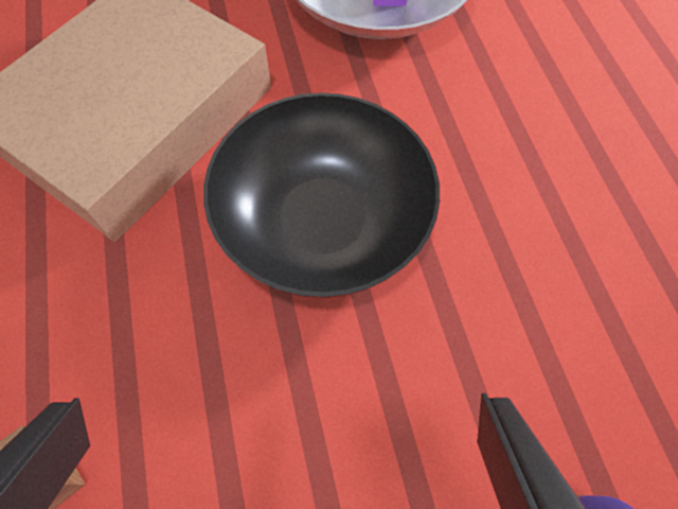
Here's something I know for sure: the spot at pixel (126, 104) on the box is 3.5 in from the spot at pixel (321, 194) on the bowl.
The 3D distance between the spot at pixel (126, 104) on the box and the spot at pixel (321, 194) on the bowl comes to 3.5 in.
